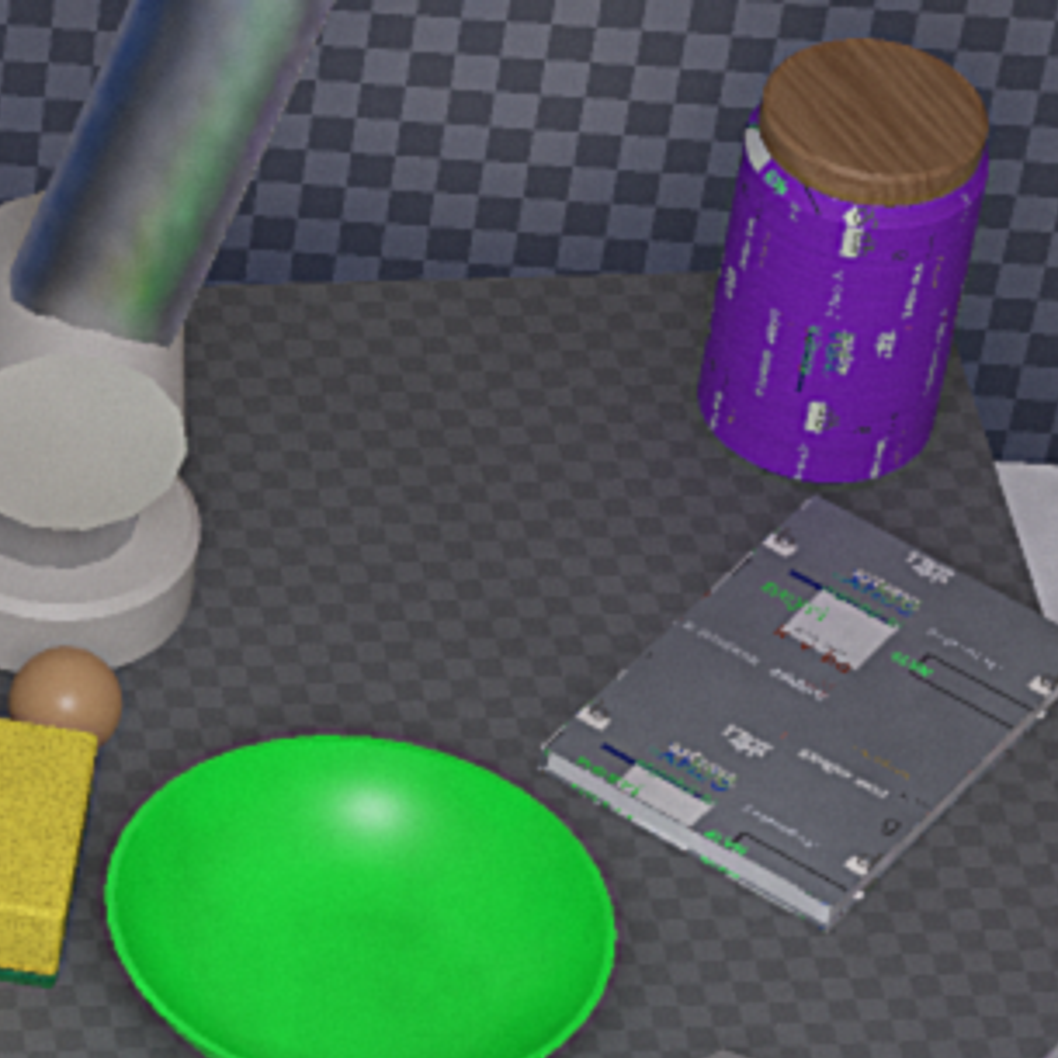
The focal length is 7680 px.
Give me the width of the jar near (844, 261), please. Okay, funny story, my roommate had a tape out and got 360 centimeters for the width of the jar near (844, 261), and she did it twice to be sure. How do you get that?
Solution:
360 centimeters can't be right, so I'll go by the picture.
Distance from the camera ~ 275.5 cm
Edges: (728, 237), (962, 284)
Size in pixels = sqrt((962 - 728)**2 + (284 - 237)**2) = 239 px
Real size = distance from the camera * size in pixels / focal length = 275.5 * 239 / 7680 = 8.6 cm
